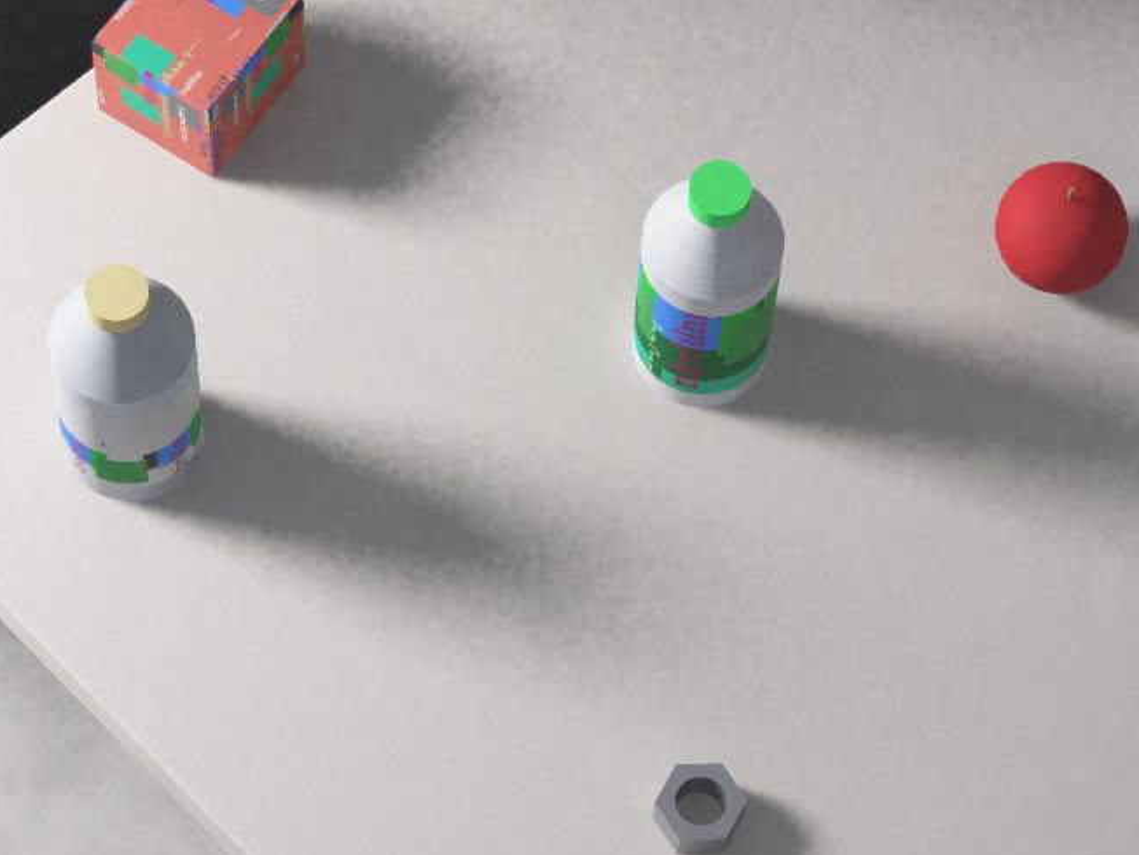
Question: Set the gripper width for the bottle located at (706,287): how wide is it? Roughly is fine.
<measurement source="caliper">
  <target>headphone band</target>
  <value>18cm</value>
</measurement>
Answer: That'd be about 7cm.

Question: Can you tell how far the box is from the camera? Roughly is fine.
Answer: Roughly 237cm from the viewpoint.

